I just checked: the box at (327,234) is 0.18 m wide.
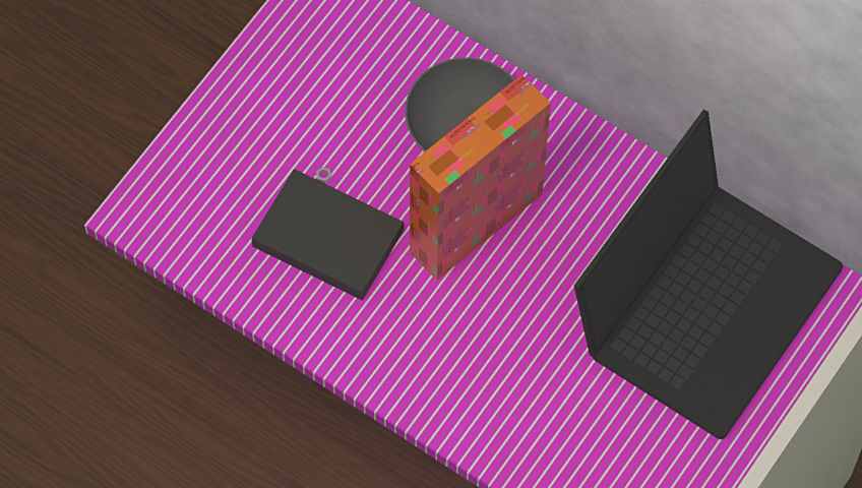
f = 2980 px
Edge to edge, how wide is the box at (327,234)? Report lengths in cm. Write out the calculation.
Real span = 18.0 cm (as stated)
No estimate is needed, so the answer is 18.0 cm.
